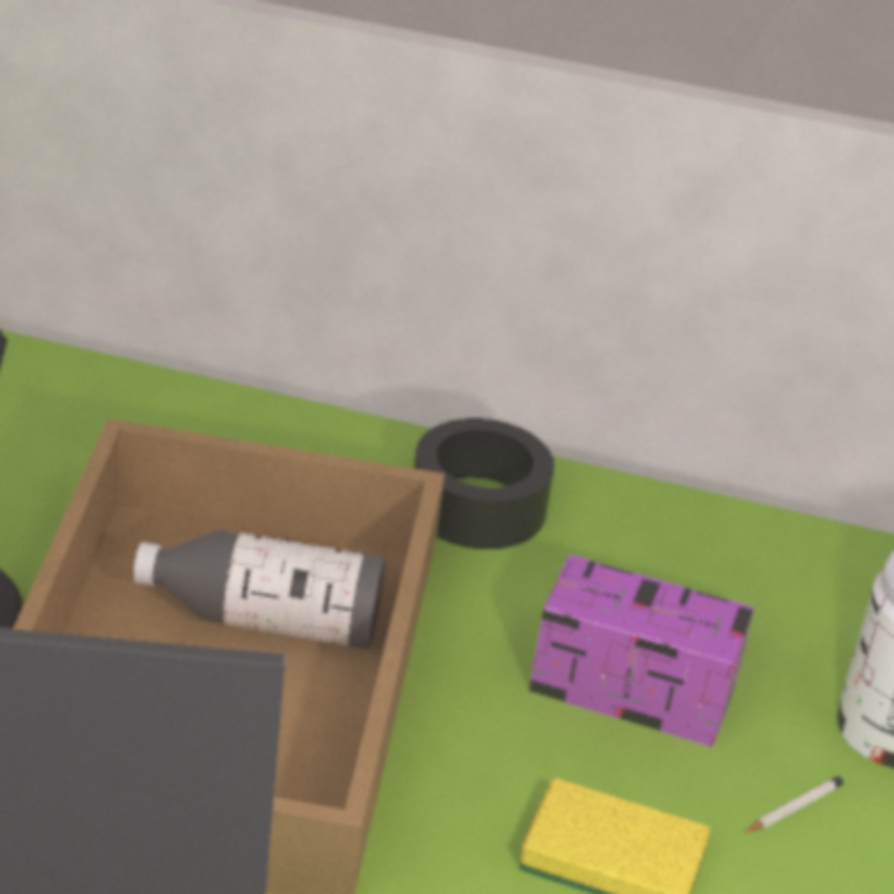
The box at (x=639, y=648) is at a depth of 1.59 m.
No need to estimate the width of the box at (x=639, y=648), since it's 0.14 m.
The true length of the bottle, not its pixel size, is 0.19 m.
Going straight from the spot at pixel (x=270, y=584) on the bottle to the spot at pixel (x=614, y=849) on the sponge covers 0.32 m.
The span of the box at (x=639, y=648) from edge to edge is 0.14 m.
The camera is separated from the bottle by 1.67 m.
